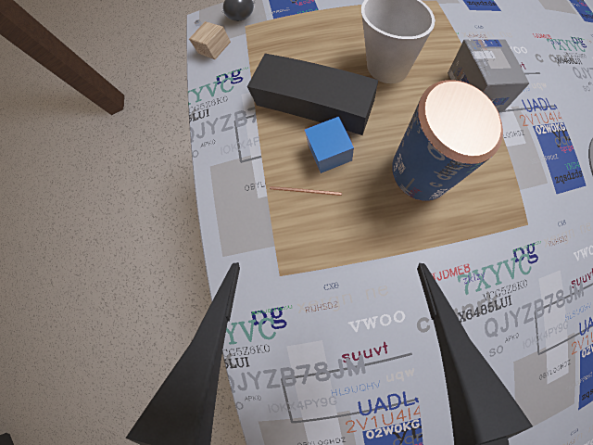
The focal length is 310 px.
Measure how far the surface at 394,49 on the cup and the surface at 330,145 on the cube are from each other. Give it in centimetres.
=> 11.4
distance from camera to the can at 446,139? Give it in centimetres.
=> 17.8
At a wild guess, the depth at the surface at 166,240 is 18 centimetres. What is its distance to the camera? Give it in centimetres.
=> 119
